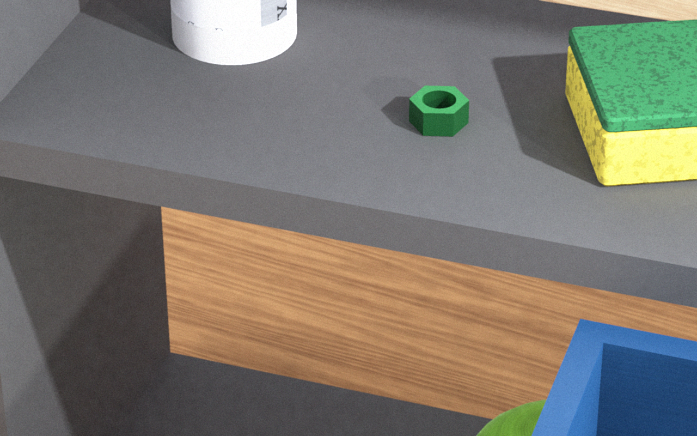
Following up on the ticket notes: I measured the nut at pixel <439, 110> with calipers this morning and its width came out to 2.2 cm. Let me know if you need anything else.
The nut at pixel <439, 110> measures 2.2 cm across.
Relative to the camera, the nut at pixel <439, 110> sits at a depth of 82.6 cm.
